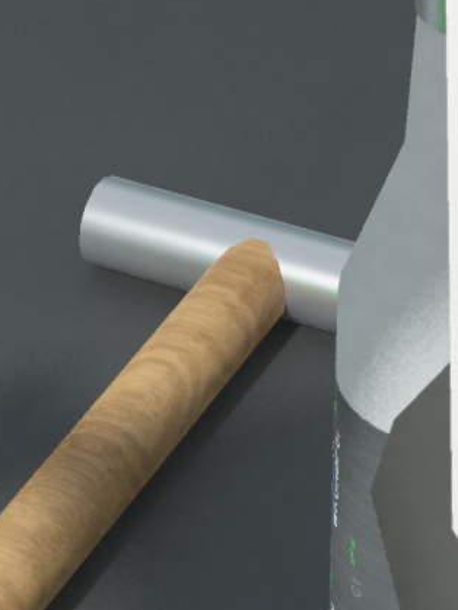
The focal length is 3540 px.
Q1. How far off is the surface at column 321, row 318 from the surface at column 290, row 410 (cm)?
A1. about 3.4 centimeters

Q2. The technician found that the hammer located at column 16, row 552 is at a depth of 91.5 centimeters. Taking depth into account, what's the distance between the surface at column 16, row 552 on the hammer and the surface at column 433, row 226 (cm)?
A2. about 18.4 centimeters

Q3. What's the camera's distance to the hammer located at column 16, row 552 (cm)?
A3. 91.5 centimeters

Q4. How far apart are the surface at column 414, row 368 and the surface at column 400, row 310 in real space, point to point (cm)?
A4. about 1.4 centimeters

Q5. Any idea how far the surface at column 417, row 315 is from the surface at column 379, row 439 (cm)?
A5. about 3.6 centimeters

